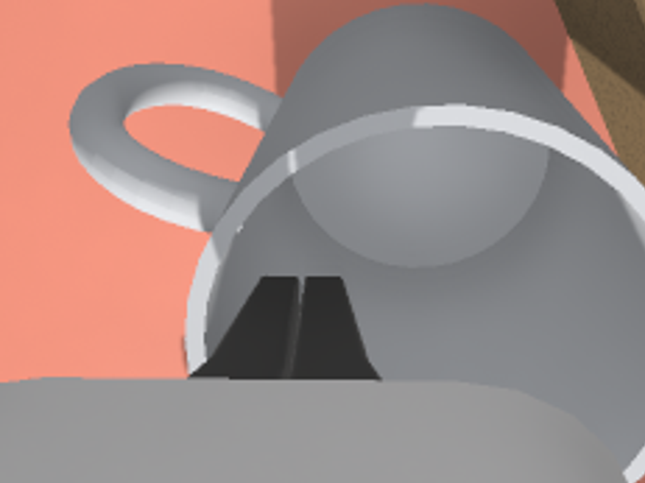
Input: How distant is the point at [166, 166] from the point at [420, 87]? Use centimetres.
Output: 4.6
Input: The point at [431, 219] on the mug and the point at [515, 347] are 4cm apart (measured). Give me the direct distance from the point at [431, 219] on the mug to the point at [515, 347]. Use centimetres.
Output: 4
